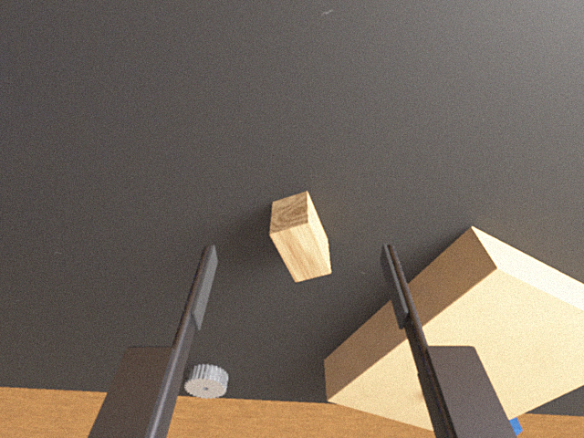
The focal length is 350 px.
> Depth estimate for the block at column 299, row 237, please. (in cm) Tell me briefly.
26.5cm, roughly.
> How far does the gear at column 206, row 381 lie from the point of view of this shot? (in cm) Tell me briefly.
The camera is 44.5cm from the gear at column 206, row 381.
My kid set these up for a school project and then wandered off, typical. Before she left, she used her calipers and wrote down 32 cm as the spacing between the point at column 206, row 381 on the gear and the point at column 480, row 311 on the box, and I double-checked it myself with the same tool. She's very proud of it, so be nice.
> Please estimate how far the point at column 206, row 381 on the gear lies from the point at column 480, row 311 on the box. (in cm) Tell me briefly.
Straight line: 32cm.
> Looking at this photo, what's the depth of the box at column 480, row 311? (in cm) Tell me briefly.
The depth is 29cm.
